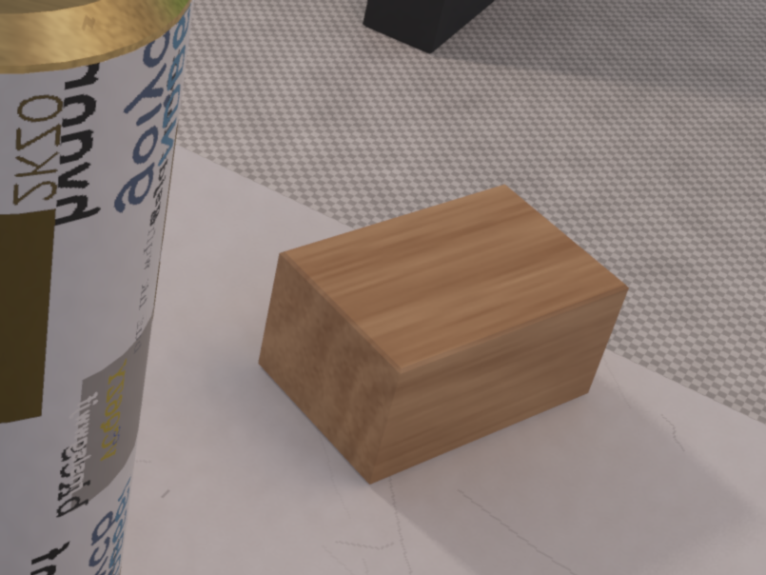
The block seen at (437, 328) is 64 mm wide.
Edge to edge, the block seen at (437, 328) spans 64 mm.
